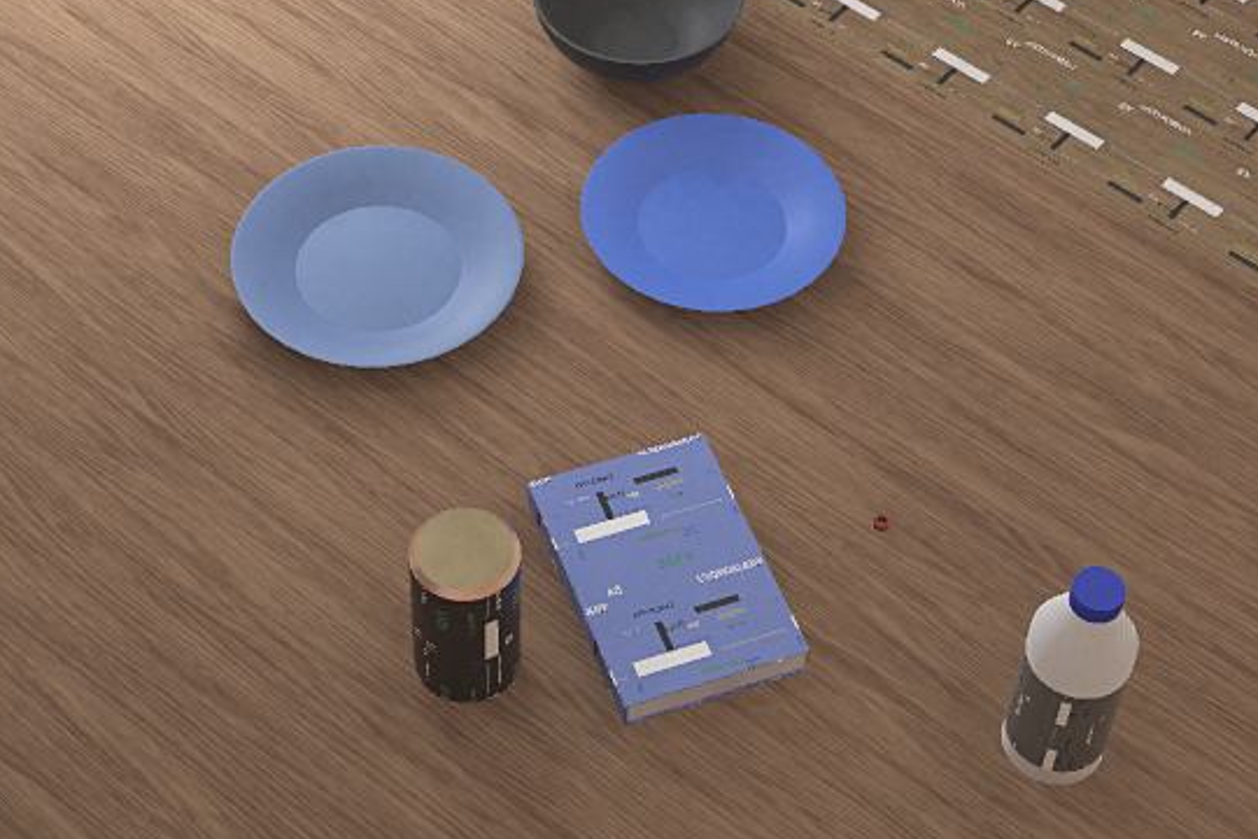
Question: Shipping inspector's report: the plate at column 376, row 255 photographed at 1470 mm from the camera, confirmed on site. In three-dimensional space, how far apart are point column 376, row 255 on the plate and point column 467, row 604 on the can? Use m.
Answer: around 0.31 m

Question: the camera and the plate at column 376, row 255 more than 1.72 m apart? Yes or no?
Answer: no

